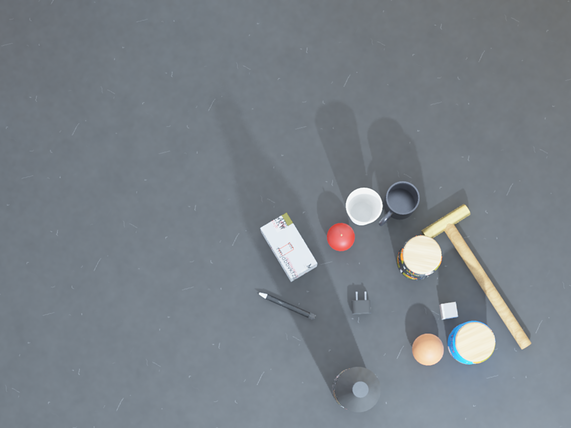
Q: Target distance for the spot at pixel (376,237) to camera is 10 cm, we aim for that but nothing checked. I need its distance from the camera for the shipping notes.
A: Close to 261 cm.
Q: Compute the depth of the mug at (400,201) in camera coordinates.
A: Its depth is about 261 cm.
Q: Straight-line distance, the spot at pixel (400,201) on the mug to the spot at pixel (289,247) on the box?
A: Estimated: 27 cm.
